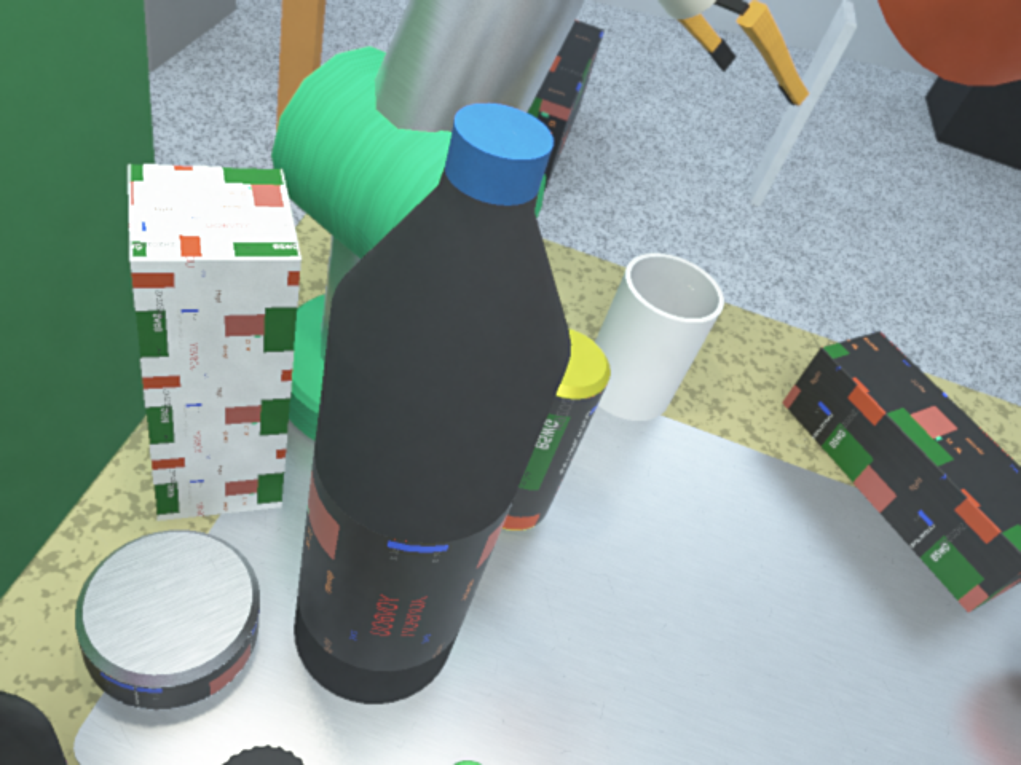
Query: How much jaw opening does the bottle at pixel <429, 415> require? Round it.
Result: 3 in
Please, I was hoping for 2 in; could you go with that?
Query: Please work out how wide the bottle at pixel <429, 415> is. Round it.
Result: 3 in
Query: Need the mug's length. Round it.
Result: 5 in
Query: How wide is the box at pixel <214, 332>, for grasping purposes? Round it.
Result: 3 in
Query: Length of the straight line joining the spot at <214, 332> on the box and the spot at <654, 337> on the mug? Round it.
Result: 12 in
